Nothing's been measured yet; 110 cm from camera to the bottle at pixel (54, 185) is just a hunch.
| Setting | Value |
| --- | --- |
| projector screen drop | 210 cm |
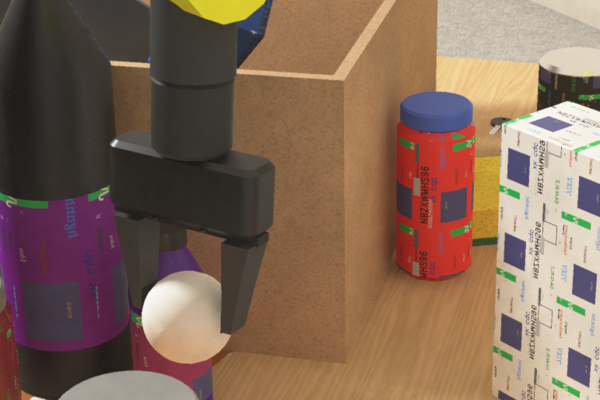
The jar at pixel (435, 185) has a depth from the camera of 118.3 cm.
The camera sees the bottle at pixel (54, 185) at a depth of 99.7 cm.
